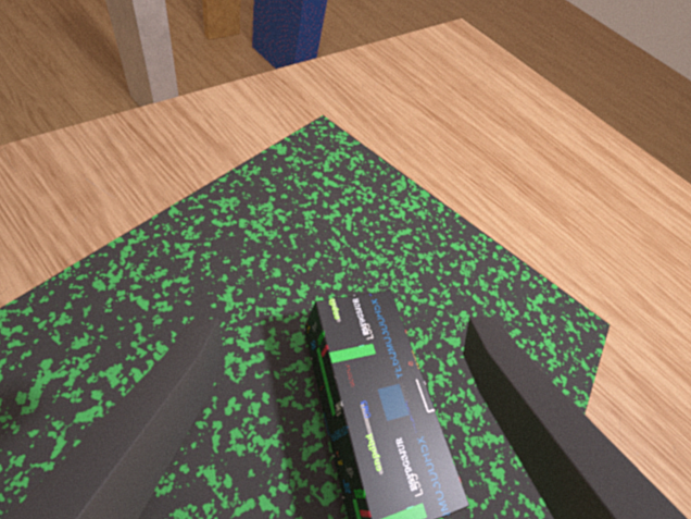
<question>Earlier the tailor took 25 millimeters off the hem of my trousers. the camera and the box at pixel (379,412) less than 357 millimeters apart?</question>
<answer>Yep</answer>
